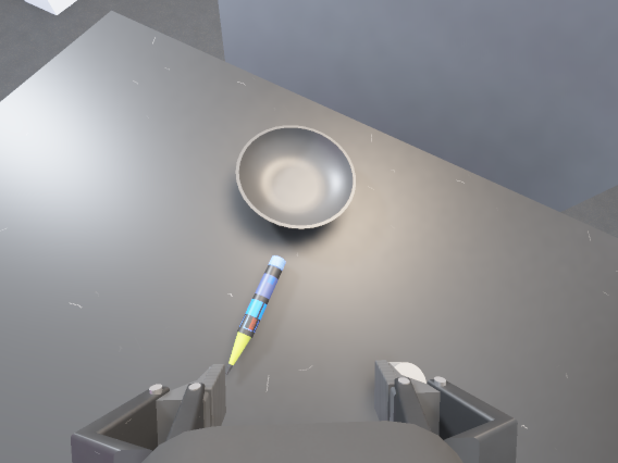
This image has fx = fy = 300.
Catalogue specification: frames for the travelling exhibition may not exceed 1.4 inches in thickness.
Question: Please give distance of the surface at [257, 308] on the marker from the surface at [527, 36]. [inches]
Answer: 21.2

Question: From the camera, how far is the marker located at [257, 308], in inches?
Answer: 9.8

